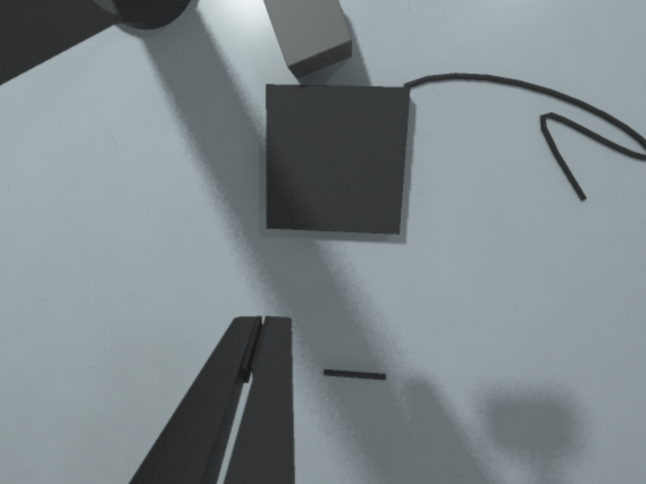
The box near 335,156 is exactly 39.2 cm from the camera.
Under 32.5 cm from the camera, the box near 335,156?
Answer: no
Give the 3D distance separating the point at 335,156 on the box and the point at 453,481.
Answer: Straight line: 46.2 cm.
